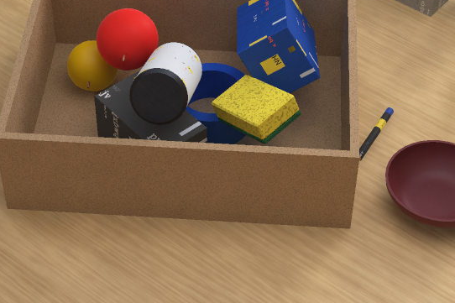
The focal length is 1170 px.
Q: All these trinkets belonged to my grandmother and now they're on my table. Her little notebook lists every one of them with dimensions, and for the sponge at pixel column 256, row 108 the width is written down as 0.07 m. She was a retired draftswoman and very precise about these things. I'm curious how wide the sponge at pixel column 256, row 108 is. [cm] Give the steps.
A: True span = 7.0 cm (given)
So the width is 7.0 cm.
